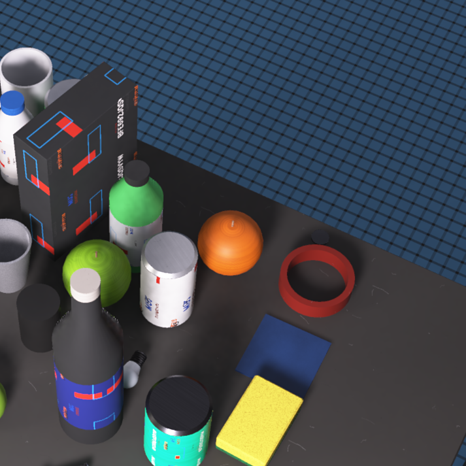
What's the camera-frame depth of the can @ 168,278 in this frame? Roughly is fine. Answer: 1.5 m.
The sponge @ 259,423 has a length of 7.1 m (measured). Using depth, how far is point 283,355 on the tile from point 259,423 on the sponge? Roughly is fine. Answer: 0.1 m.
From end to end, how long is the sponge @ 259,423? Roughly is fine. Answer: I think there's been a mix-up: it looks like 0.1 m, not 7.1 m.
